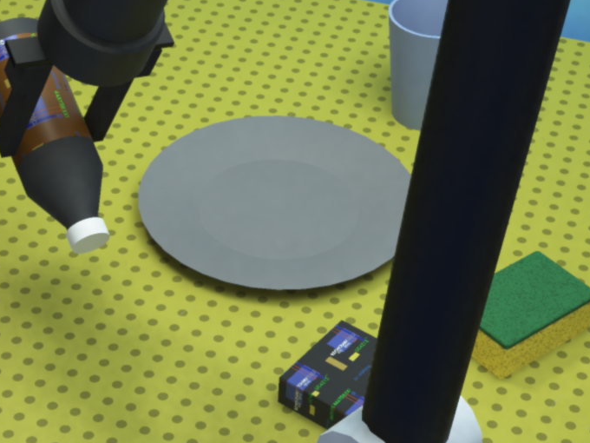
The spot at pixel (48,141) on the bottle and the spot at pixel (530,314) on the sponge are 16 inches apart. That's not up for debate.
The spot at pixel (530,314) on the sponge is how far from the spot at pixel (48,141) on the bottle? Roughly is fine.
16 inches
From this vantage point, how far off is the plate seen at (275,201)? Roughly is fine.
53 inches
